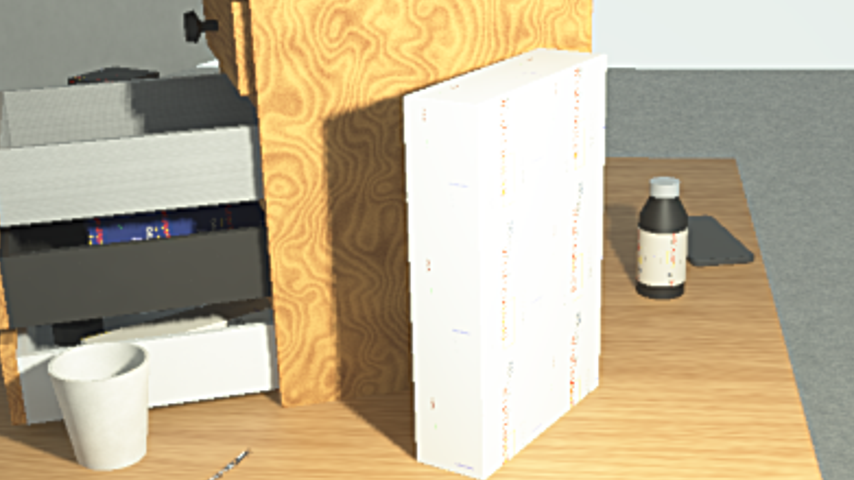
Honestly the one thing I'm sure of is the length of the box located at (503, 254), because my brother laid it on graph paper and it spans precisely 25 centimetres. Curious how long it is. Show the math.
Actual size = 25.0 cm (given)
So the length is 25.0 cm.
